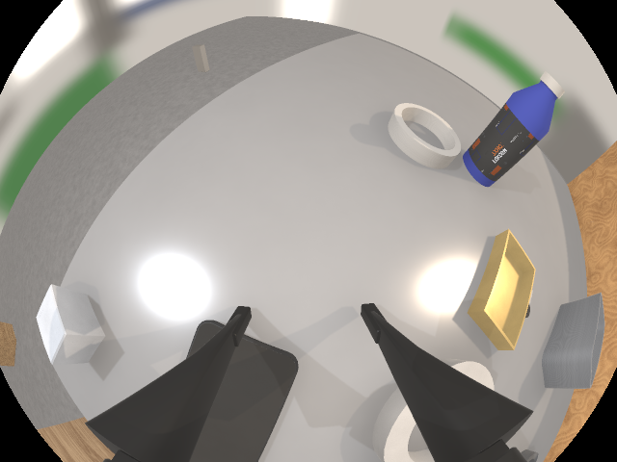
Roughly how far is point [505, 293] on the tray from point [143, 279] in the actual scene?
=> Around 352 millimeters.
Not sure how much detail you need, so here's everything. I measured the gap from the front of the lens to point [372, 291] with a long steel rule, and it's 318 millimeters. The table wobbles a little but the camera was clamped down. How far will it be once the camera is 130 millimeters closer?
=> 188 millimeters.
